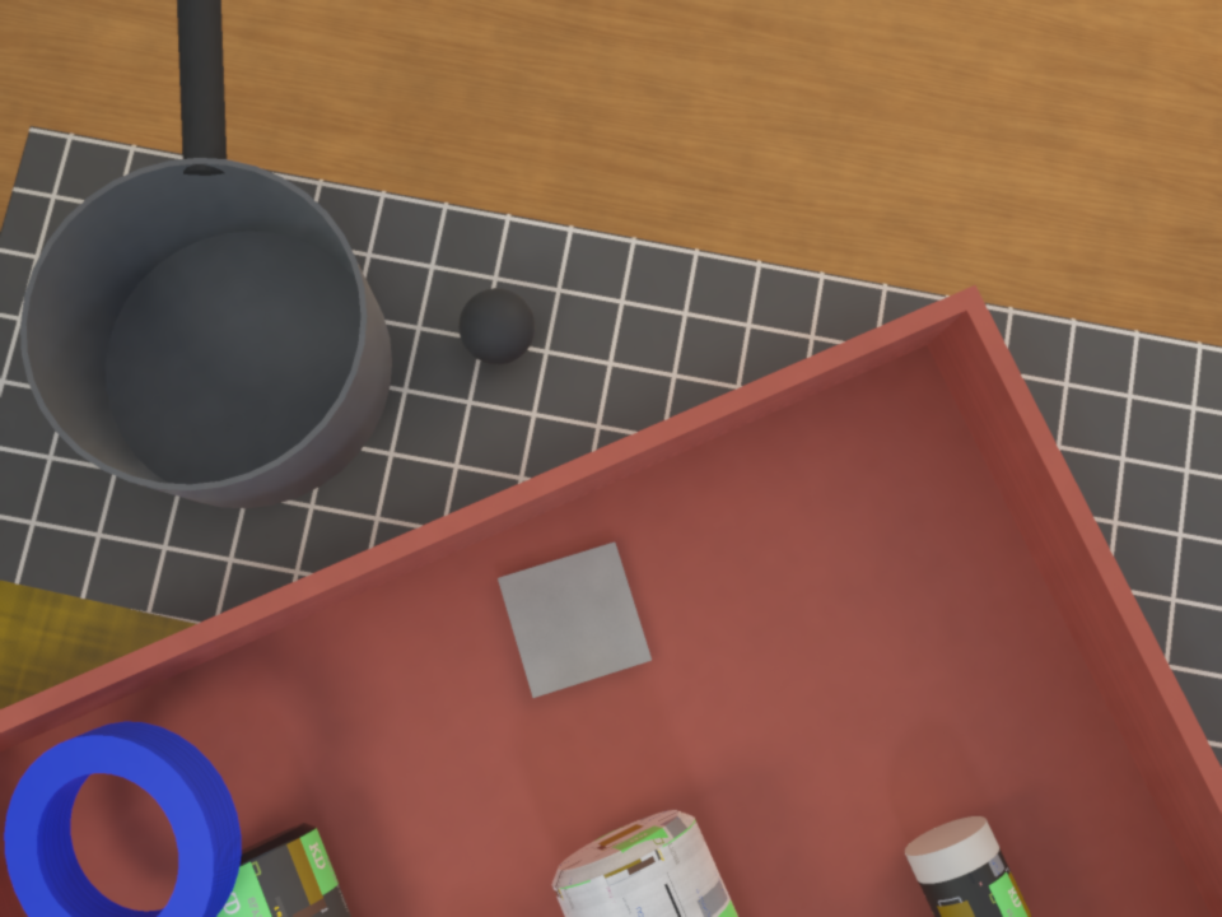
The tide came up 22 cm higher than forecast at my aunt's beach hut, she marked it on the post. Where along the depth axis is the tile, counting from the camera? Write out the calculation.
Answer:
Real span ≈ 6.8 cm
Edge pixels: (515, 638), (633, 601)
Span in the image = √((633 - 515)² + (638 - 601)²) = 124 px
Focal length ≈ 1180 px
Distance from the camera = focal length × real span / span in the image = 1180 × 6.8 / 124 = 64.7 cm
